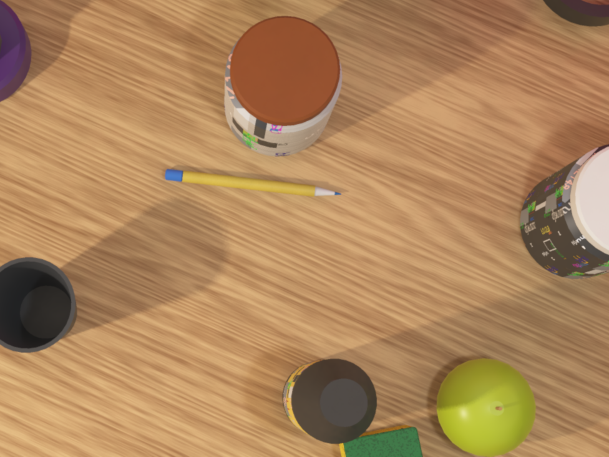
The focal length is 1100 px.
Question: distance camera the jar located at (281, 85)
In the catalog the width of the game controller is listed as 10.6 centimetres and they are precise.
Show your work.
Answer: Actual size ~ 8.5 cm
Edge pixels: (226, 62), (332, 108)
Size in pixels = sqrt((332 - 226)**2 + (108 - 62)**2) = 116 px
Distance from the camera = focal length * actual size / size in pixels = 1100 * 8.5 / 116 = 80.6 cm
